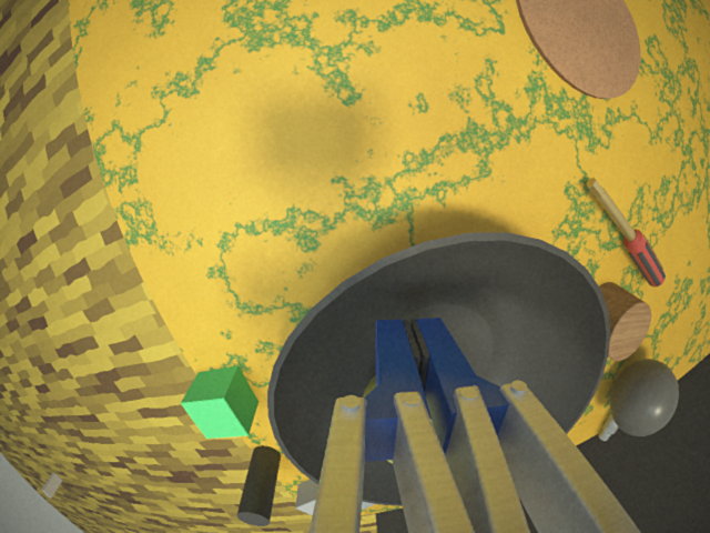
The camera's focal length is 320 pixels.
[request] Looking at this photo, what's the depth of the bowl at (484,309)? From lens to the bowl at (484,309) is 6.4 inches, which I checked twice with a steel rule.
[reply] 6.4 inches.
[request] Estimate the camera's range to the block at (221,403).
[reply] About 5.9 inches.
